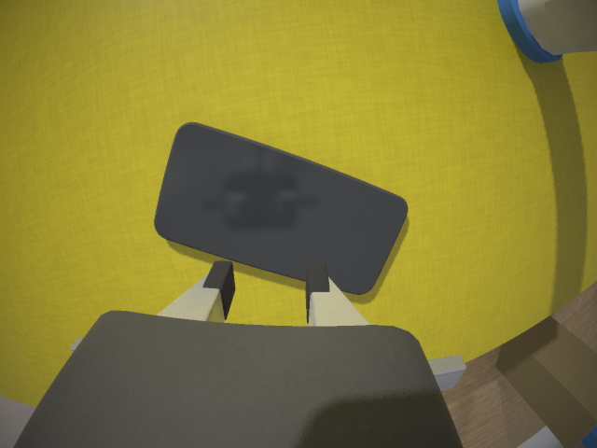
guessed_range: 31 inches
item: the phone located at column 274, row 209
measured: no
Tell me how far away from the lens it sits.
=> 6.7 inches
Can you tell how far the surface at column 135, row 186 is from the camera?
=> 6.4 inches
